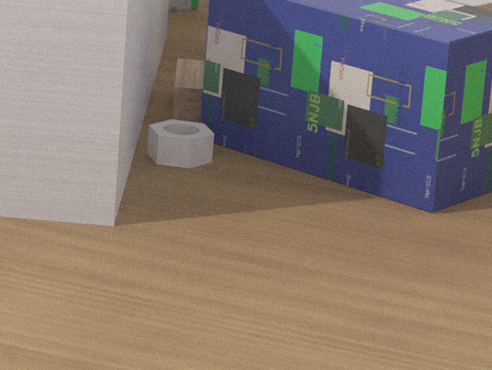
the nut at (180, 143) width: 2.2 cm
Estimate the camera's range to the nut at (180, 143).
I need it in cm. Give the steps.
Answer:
Physical size ≈ 2.2 cm (as stated)
Edge pixels: (147, 141), (212, 146)
Size in pixels = √((212 - 147)² + (146 - 141)²) = 65 px
Focal length ≈ 2620 px
Distance from the camera = focal length × physical size / size in pixels = 2620 × 2.2 / 65 = 88.7 cm
